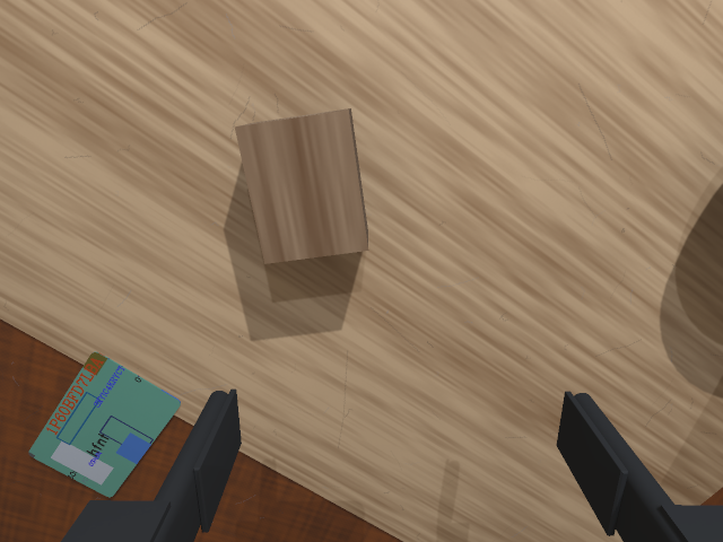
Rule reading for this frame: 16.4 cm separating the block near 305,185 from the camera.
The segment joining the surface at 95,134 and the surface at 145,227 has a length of 3.9 cm.
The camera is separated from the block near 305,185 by 16.4 cm.
